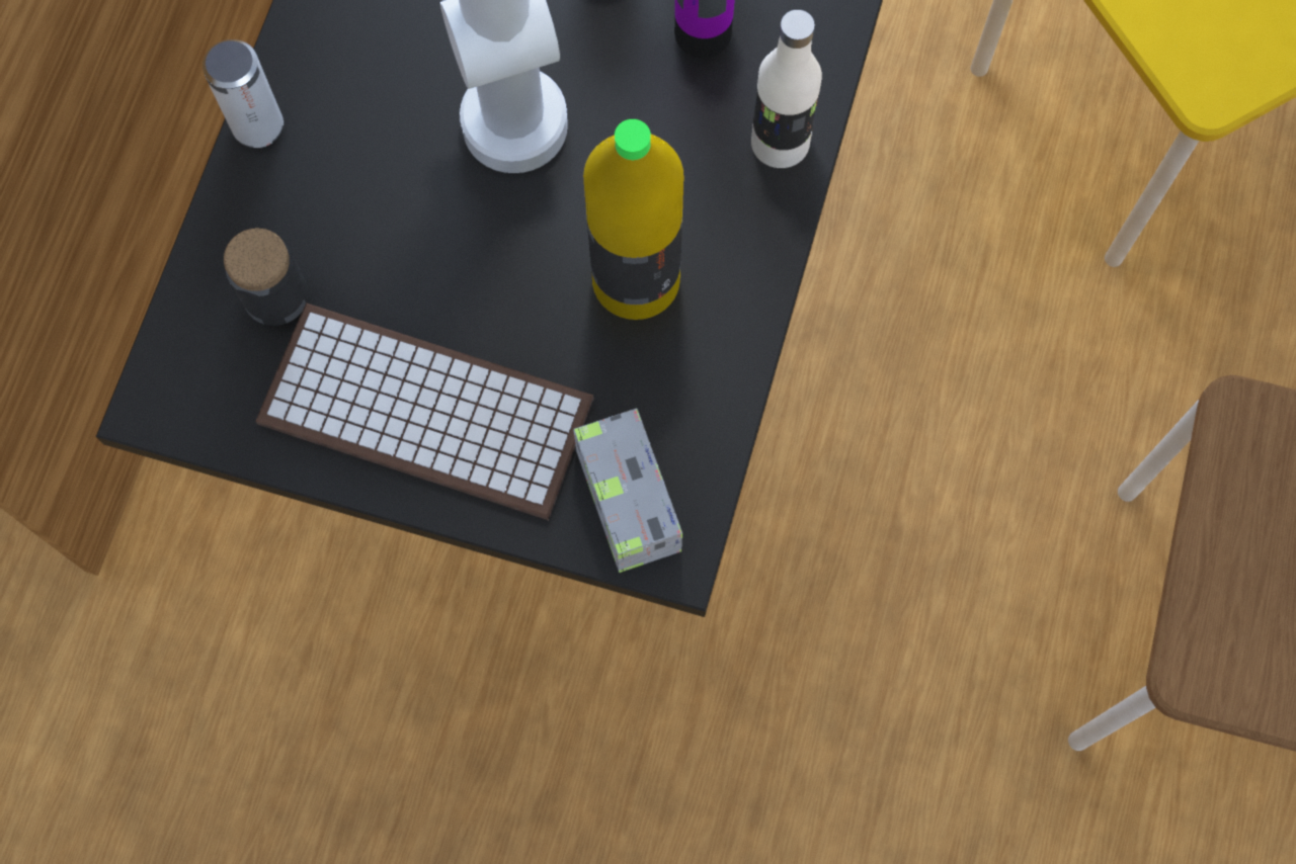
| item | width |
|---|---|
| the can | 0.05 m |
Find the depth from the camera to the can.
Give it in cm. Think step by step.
True size = 5.0 cm (your figure)
Edge pixels: (220, 105), (267, 82)
Size in the image = √((267 - 220)² + (105 - 82)²) = 52 px
Focal length ≈ 1790 px
Distance = focal length × true size / size in the image = 1790 × 5.0 / 52 = 172.1 cm
